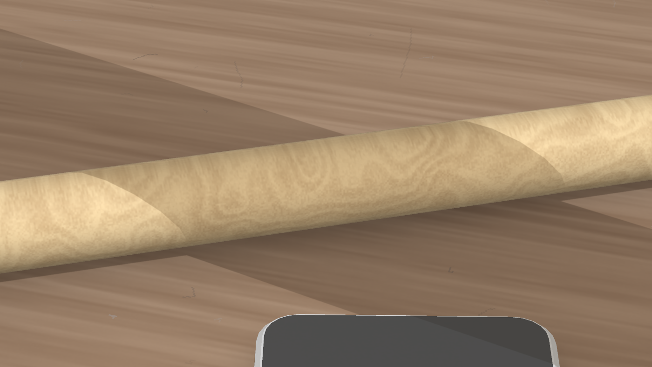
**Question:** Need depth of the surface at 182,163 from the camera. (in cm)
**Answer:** 47.7

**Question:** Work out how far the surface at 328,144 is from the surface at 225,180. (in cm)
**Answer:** 3.2

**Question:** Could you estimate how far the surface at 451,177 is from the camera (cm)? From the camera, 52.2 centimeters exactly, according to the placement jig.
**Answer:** 52.2

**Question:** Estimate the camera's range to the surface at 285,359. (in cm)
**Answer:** 46.4

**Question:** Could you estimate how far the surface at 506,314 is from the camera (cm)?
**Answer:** 49.6

